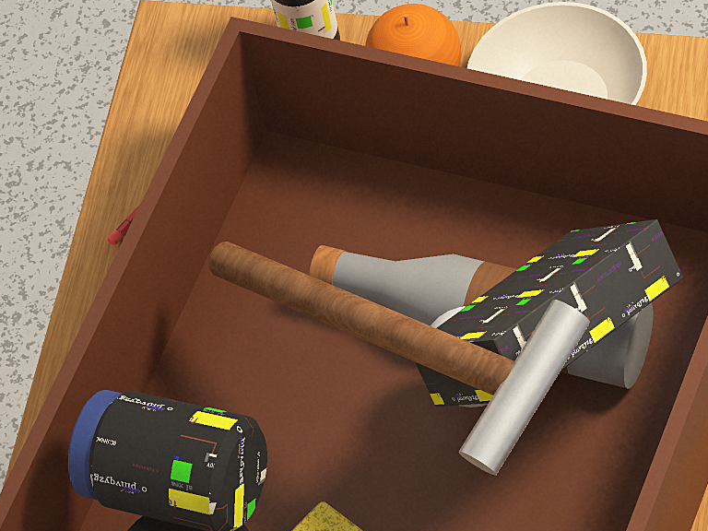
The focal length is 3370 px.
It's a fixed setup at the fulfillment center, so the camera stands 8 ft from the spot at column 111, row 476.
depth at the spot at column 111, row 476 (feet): 8
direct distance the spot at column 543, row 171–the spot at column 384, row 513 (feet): 1
